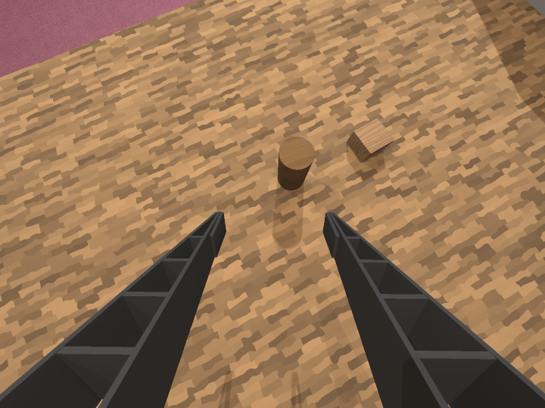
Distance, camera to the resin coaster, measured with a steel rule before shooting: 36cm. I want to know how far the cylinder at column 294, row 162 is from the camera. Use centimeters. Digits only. 21.7
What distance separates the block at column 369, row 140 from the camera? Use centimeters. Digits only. 27.7
